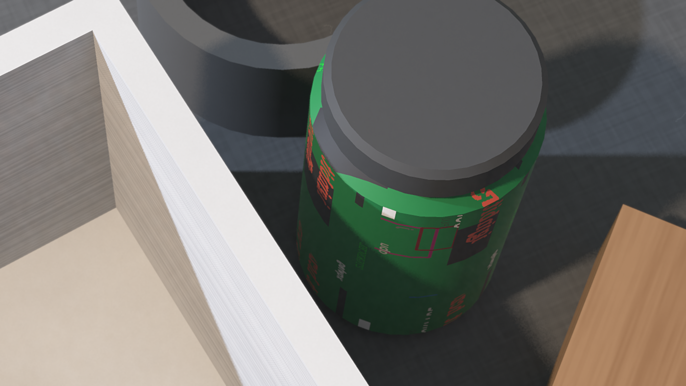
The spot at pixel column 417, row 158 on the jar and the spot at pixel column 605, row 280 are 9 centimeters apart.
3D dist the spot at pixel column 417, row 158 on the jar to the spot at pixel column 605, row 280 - 9 centimeters
